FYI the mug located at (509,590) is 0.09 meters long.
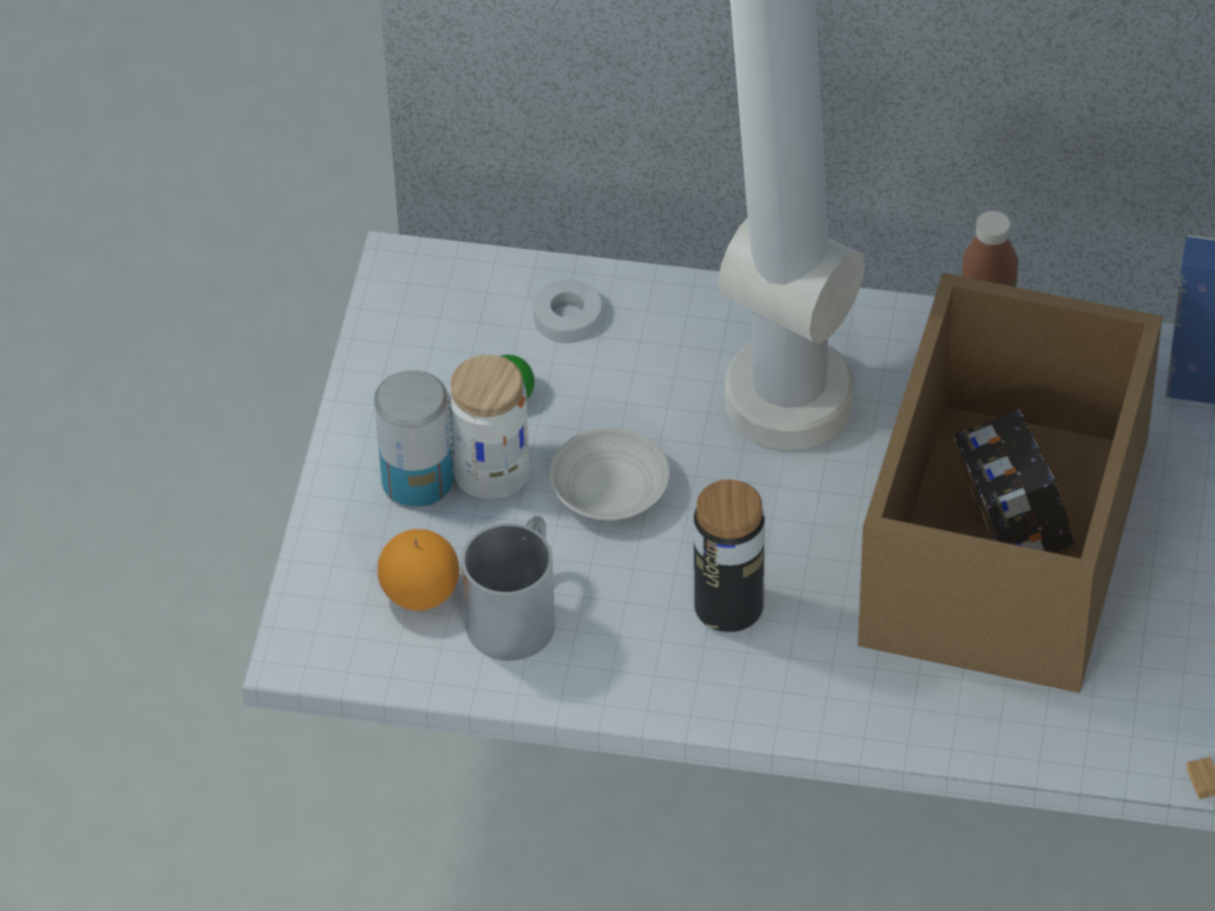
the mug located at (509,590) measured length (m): 0.09
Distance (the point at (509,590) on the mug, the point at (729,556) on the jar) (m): 0.17
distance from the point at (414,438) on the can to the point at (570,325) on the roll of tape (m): 0.19
